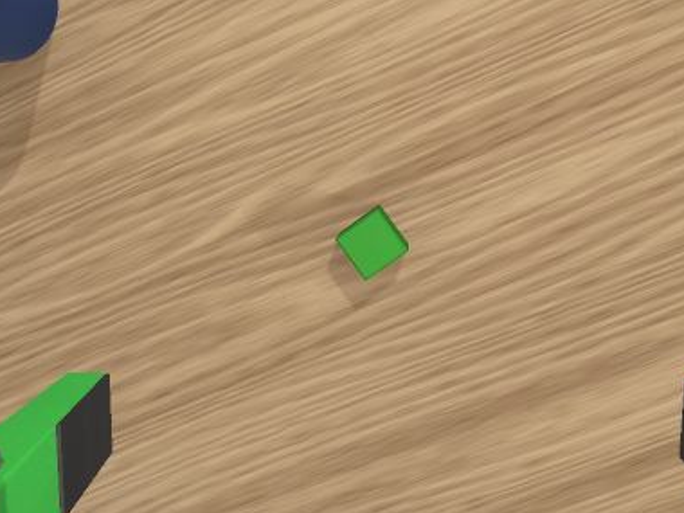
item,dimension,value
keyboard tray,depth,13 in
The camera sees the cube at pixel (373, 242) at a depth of 13.1 in.
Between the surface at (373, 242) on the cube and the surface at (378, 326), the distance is 2.2 in.
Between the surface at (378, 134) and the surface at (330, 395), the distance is 5.7 in.
